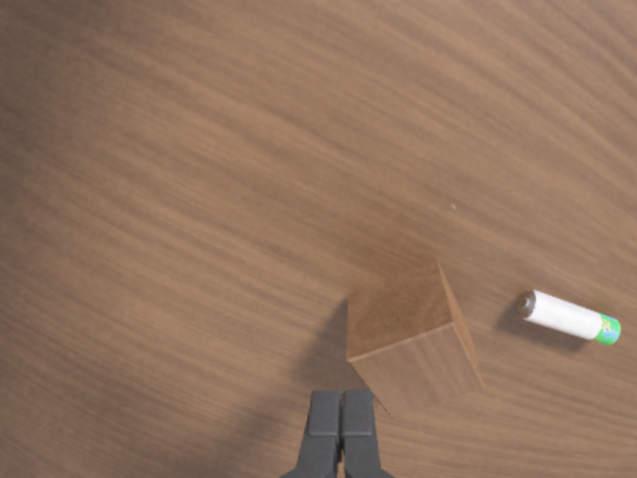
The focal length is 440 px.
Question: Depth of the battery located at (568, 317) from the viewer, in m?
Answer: 0.129 m

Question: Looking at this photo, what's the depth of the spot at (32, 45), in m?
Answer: 0.107 m

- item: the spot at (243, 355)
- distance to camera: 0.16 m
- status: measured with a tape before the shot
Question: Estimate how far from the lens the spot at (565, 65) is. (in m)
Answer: 0.097 m

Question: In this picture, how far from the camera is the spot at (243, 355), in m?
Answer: 0.16 m

